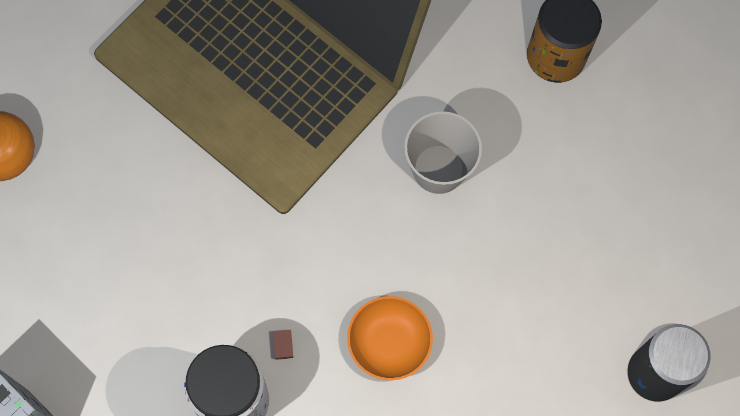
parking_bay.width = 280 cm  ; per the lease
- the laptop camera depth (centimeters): 163
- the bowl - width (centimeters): 10
